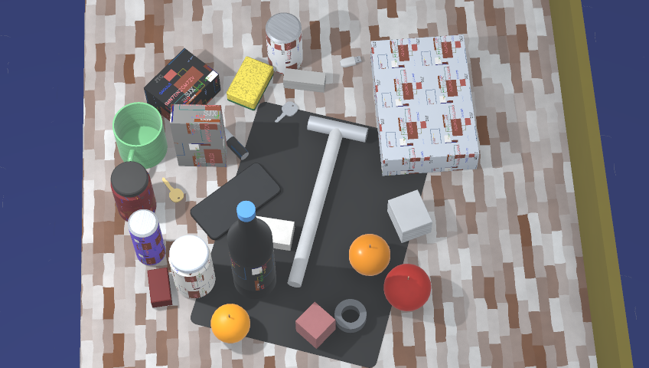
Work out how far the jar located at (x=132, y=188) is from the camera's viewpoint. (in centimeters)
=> About 276cm.
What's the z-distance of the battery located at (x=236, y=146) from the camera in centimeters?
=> About 291cm.
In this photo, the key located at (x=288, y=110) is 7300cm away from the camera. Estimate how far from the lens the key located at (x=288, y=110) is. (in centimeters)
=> That 7300cm doesn't fit this picture. I'd estimate 296cm.
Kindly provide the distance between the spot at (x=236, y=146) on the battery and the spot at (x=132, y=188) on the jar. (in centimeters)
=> About 24cm.
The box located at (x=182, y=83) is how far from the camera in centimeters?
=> About 292cm.
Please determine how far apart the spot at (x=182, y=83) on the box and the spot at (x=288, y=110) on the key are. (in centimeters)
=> About 20cm.
